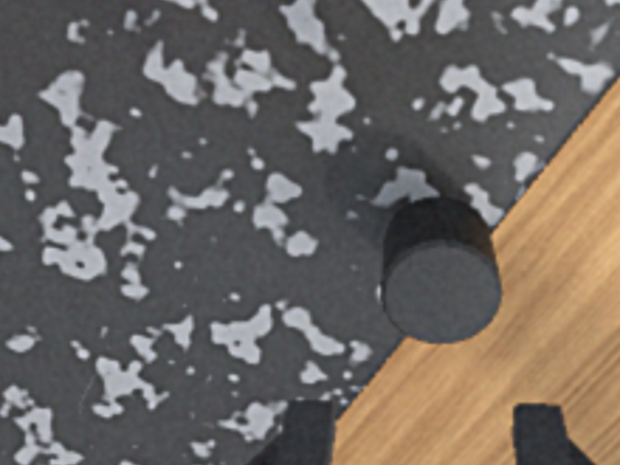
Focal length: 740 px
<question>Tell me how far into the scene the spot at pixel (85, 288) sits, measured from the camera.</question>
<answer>20.1 centimetres</answer>
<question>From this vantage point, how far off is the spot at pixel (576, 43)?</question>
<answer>15.4 centimetres</answer>
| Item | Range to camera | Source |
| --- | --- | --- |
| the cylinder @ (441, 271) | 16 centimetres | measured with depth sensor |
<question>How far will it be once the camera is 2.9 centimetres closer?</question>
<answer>13.1 centimetres</answer>
